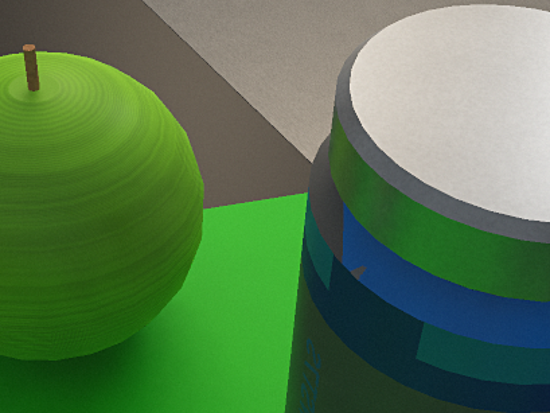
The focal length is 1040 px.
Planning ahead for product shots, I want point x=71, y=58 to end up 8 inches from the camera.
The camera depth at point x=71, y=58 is 10 inches.
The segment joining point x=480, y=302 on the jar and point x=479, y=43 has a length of 2 inches.
